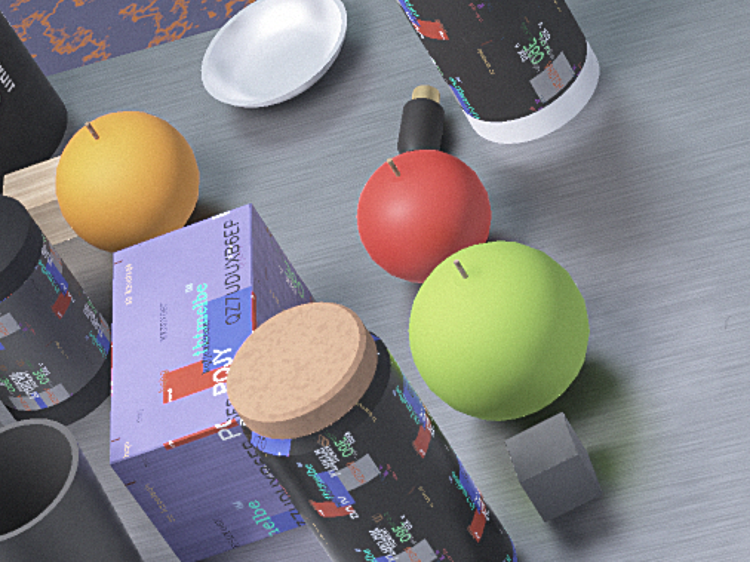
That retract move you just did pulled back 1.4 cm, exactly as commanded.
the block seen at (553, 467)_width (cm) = 3
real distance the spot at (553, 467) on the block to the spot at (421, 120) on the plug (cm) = 26
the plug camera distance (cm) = 194
